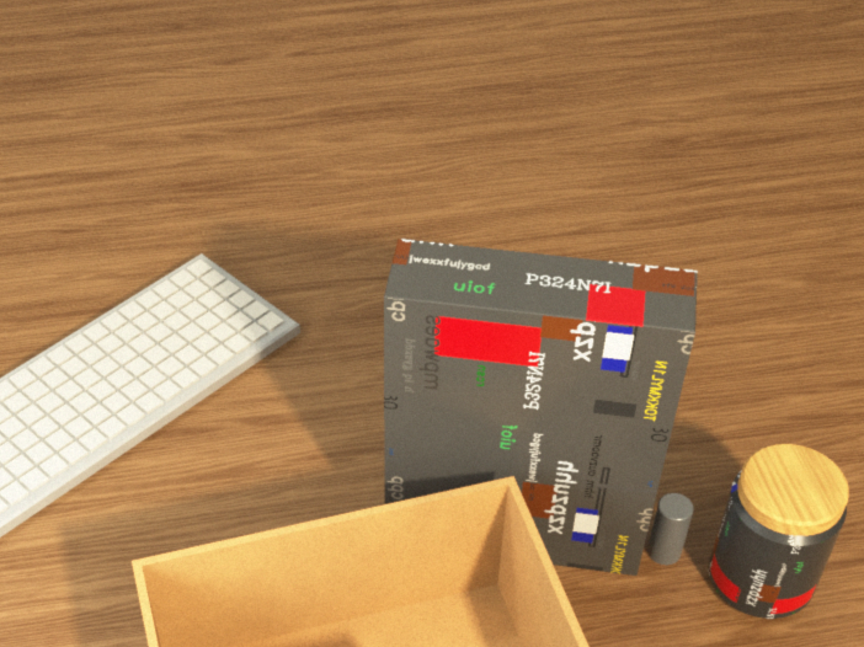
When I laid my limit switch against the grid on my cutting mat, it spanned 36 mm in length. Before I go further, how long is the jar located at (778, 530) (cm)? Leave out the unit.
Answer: 12.7
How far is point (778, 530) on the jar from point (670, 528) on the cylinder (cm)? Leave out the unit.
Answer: 9.3
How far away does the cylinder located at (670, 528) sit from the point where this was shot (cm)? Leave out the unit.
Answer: 98.9
